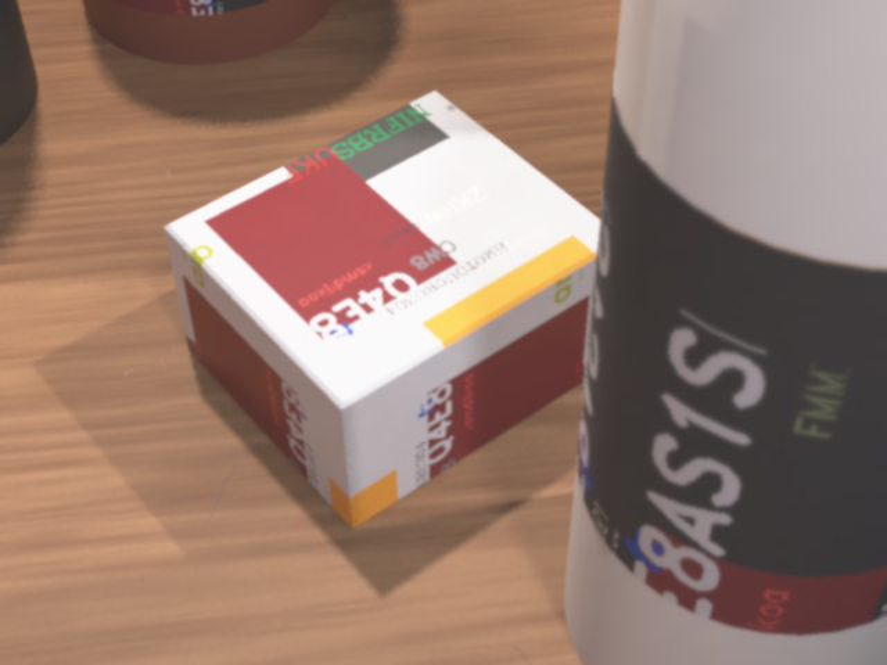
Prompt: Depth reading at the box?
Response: Close to 10.4 in.

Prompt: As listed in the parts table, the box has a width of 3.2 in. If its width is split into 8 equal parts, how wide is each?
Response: Going by the figure you gave, it's 0.4 in.

